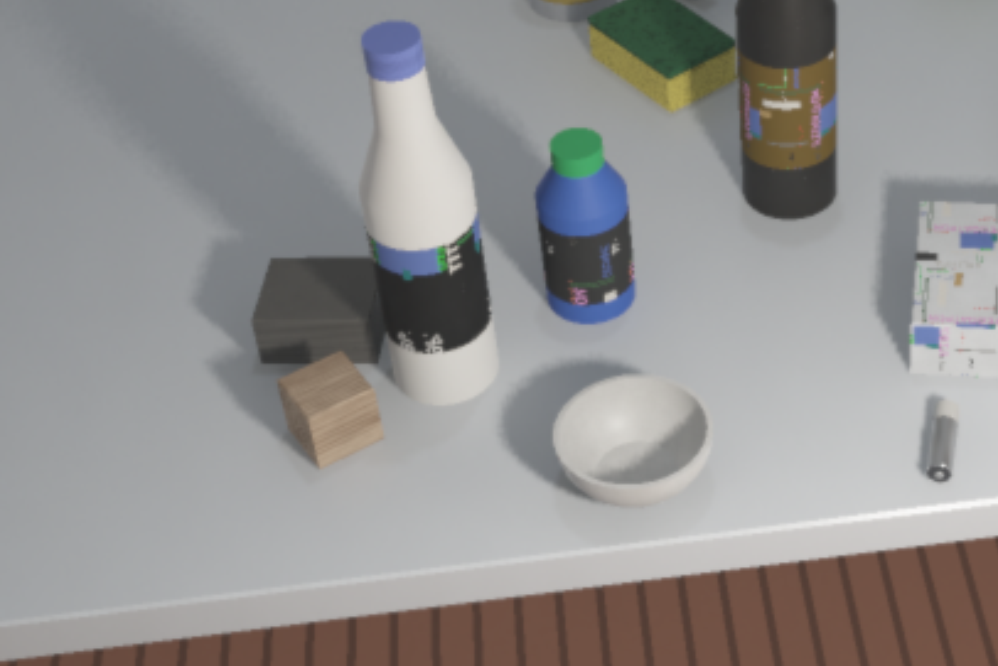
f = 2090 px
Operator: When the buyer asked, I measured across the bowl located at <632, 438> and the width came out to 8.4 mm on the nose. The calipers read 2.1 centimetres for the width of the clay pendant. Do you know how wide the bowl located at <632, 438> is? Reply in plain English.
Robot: Roughly 8.4 centimetres. The 8.4 mm figure must have the wrong number or unit.
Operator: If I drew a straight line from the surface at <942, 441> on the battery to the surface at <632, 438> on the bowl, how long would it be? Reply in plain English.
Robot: roughly 17 centimetres
